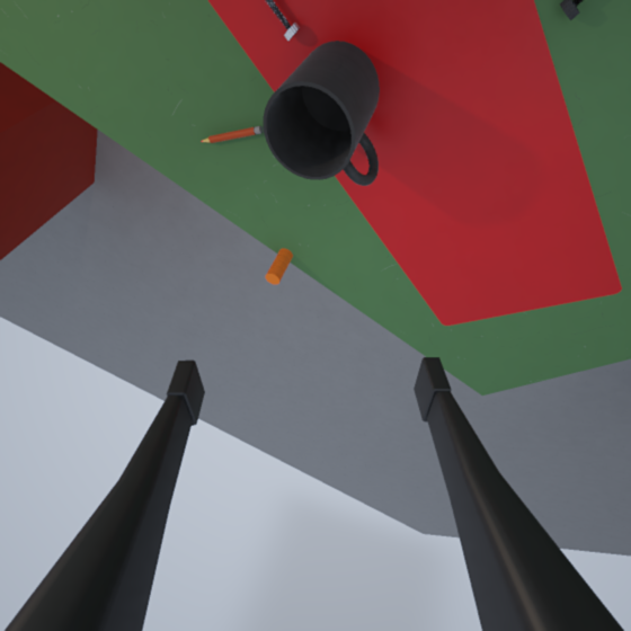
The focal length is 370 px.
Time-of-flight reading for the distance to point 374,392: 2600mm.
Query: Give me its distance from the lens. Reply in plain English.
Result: That's 2600mm.
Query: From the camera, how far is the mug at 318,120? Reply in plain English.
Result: 390mm.
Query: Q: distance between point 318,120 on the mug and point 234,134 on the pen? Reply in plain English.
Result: It comes to 106mm.
